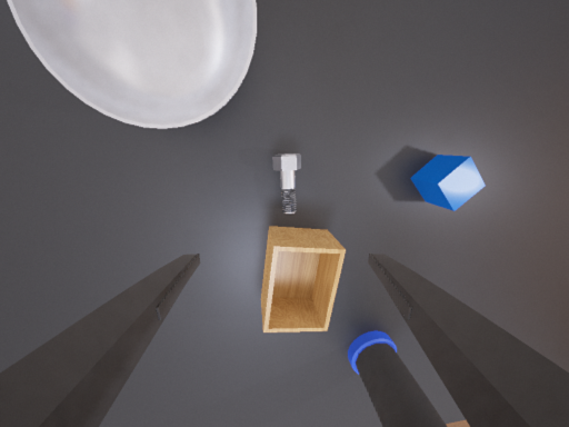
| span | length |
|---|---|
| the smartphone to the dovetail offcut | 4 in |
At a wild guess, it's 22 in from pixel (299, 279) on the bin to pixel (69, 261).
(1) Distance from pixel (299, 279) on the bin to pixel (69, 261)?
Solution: That's roughly 12 in.
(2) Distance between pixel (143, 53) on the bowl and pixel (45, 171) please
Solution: approx 7 in
